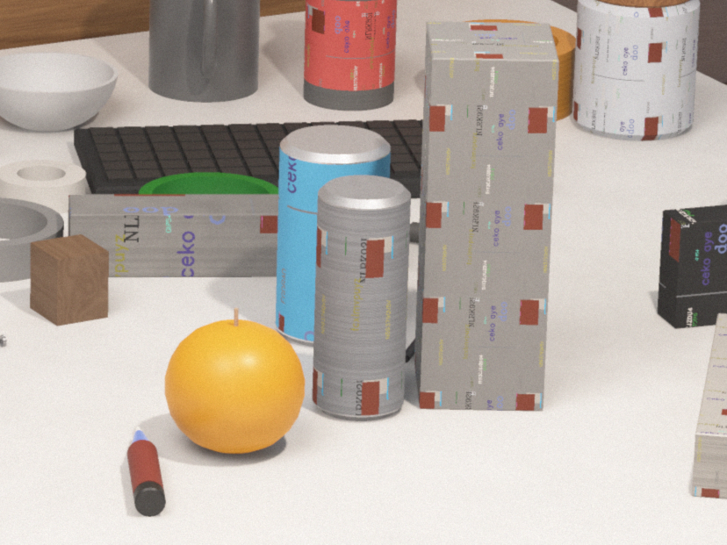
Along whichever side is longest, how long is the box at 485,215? 0.22 m
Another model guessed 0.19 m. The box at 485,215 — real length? 0.22 m
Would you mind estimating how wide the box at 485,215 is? 0.08 m
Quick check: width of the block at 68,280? 0.05 m
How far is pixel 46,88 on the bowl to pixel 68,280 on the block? 0.44 m
